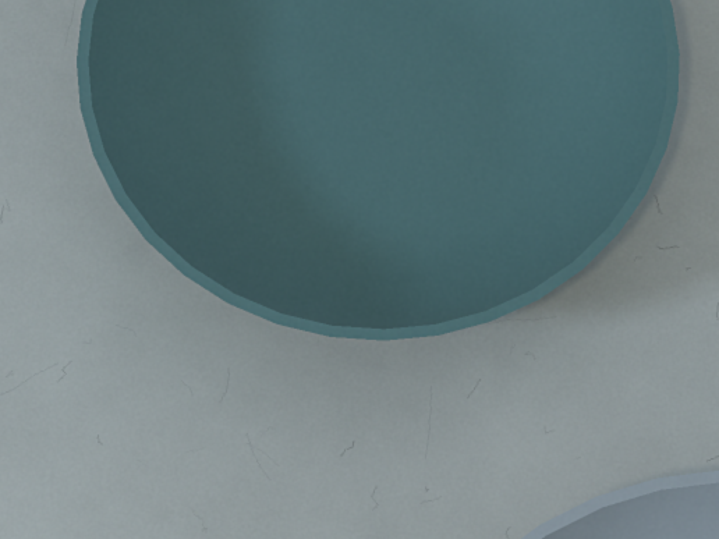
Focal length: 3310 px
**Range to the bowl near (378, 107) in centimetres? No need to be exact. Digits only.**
87

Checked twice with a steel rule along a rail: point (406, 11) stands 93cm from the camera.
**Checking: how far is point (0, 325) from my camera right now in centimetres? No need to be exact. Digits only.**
90

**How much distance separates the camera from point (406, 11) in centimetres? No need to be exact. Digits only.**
93

